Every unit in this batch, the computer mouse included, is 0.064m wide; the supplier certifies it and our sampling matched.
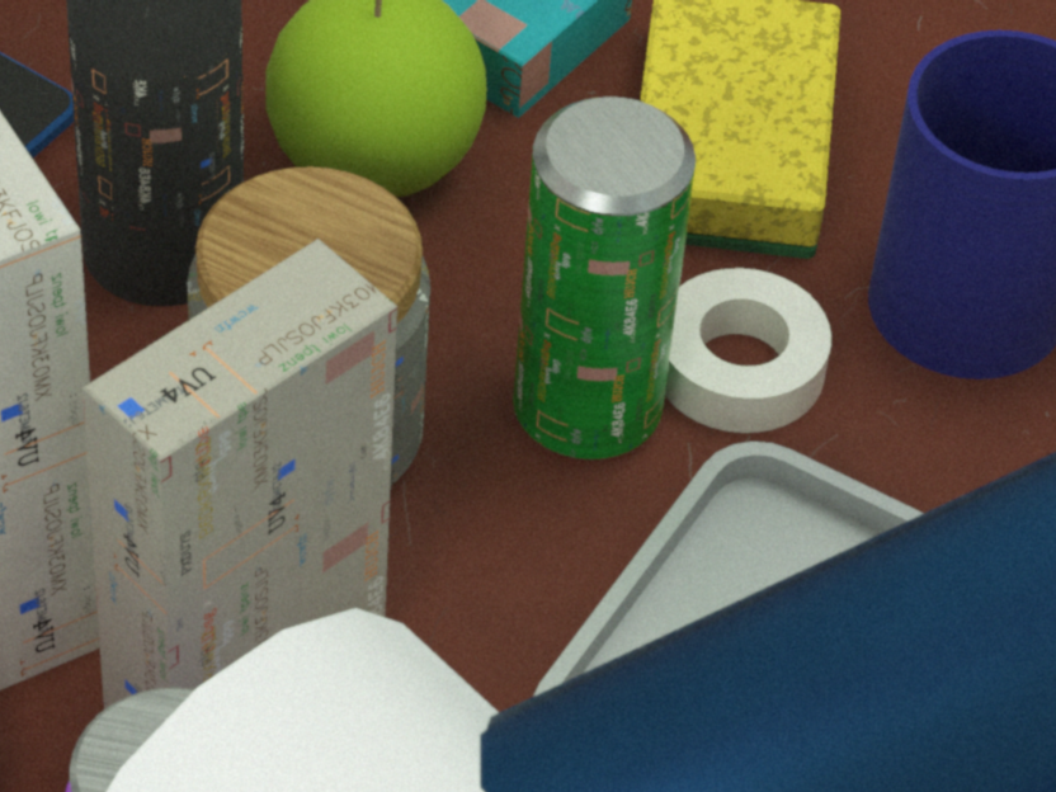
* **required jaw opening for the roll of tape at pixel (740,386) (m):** 0.055
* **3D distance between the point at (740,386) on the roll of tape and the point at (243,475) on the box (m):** 0.255
